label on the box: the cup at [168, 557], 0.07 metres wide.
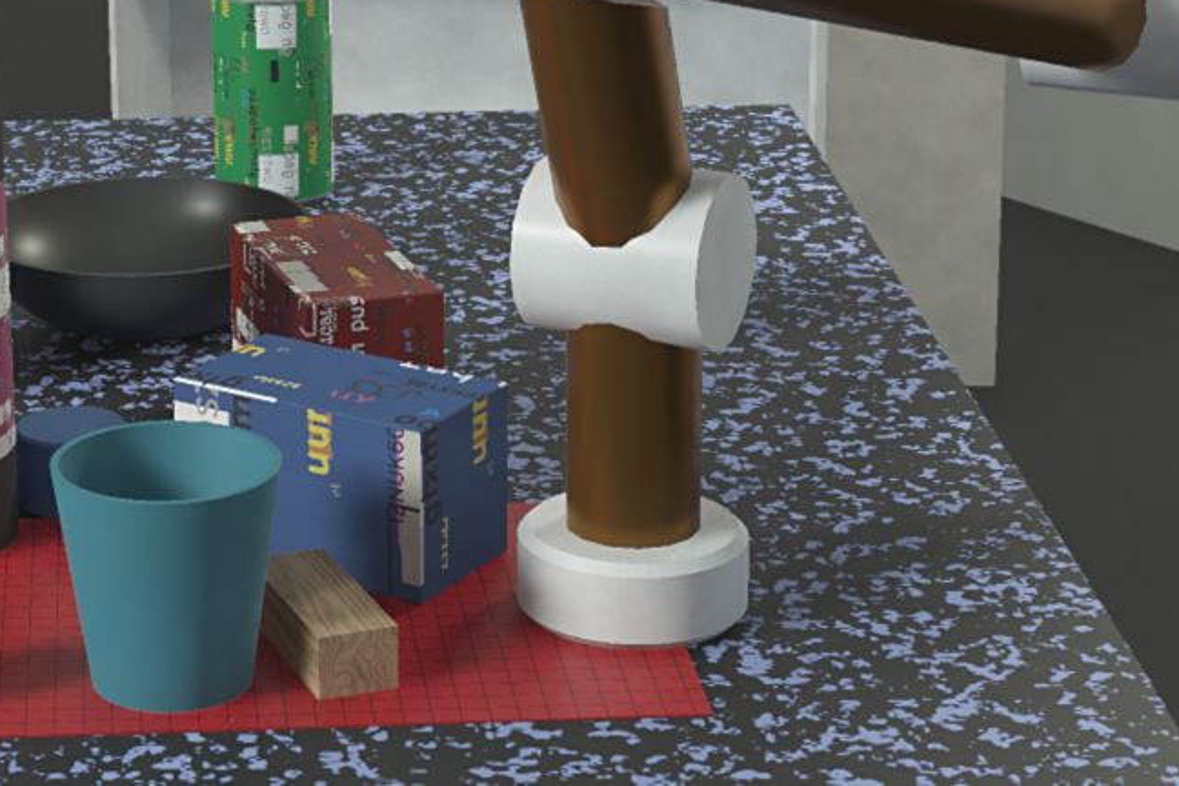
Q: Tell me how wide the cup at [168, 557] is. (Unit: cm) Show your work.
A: Real size ≈ 7.0 cm (from the question)
No estimate is needed, so the answer is 7.0 cm.
